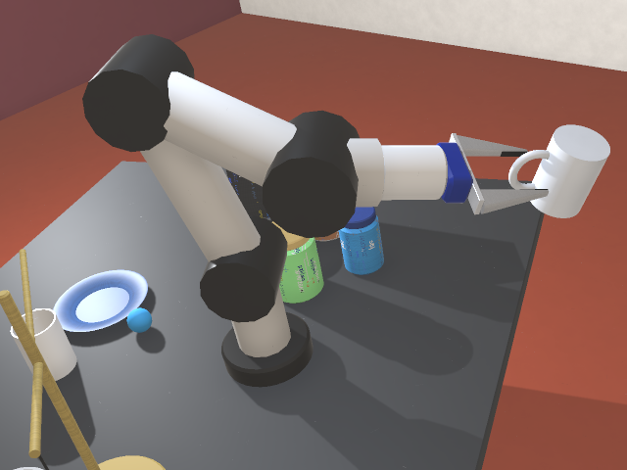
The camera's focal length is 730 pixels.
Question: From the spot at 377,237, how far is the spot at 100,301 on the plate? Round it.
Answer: About 50 cm.

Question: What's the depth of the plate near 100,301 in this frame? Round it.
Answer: About 128 cm.

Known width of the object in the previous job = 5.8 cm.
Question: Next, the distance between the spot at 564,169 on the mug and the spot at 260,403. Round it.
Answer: About 51 cm.

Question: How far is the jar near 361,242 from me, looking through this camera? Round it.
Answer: About 117 cm.

